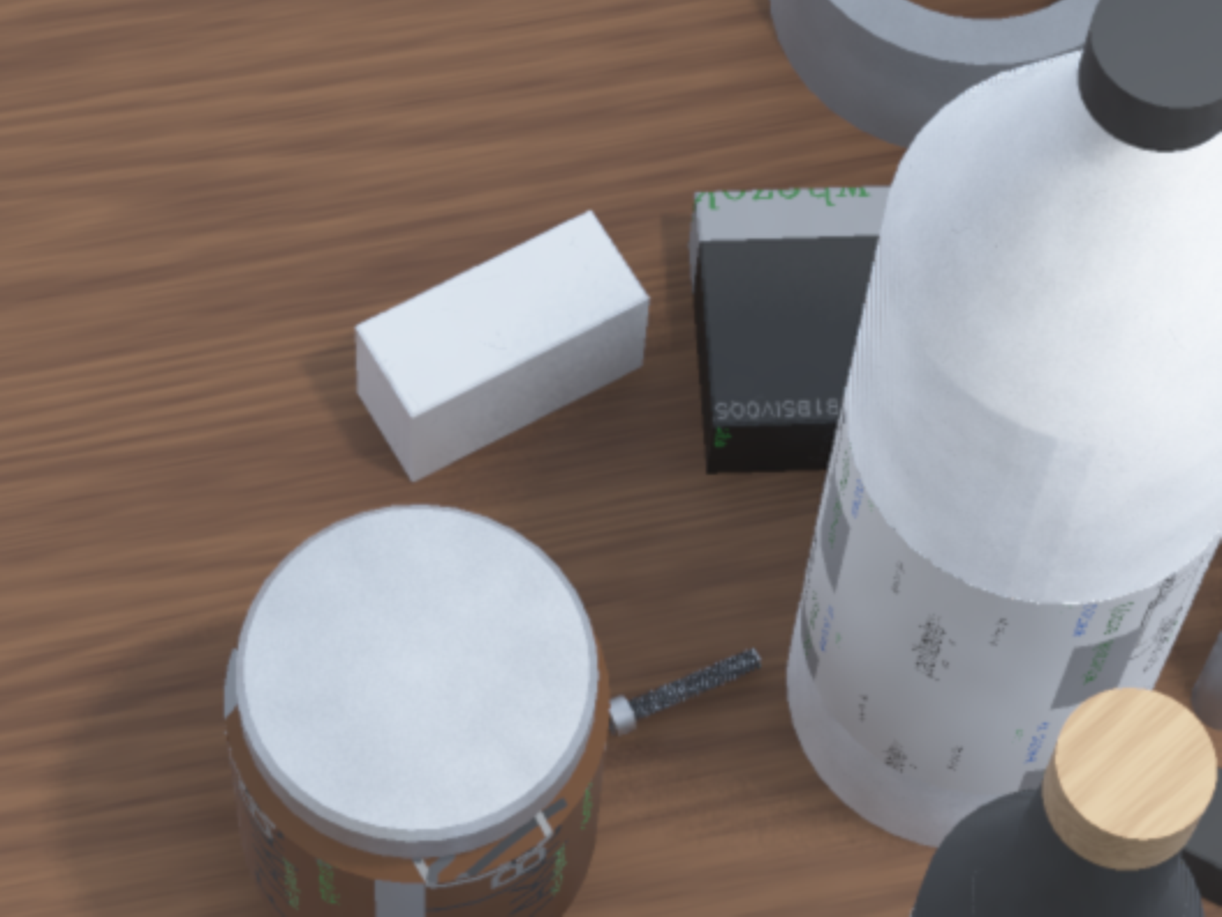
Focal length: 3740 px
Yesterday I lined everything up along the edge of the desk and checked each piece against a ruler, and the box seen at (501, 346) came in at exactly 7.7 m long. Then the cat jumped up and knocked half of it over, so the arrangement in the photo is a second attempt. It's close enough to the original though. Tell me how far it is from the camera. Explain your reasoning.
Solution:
7.7 m can't be right, so I'll go by the picture.
Real size ≈ 7.7 cm
Edge pixels: (370, 411), (635, 278)
Size in pixels = √((635 − 370)² + (411 − 278)²) = 297 px
Depth = focal length × real size ÷ size in pixels = 3740 × 7.7 ÷ 297 = 97.0 cm
